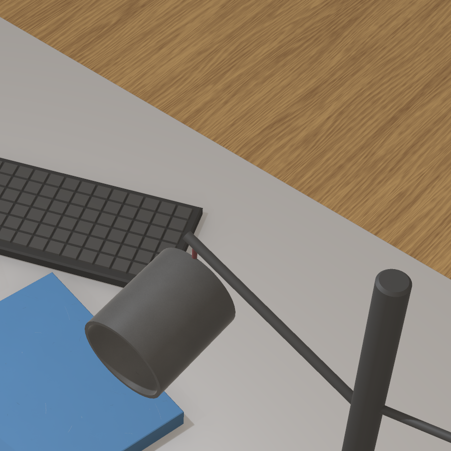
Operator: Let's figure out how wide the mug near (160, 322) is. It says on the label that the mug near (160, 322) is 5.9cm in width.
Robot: 5.9cm
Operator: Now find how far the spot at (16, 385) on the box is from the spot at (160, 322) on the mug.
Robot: 34cm
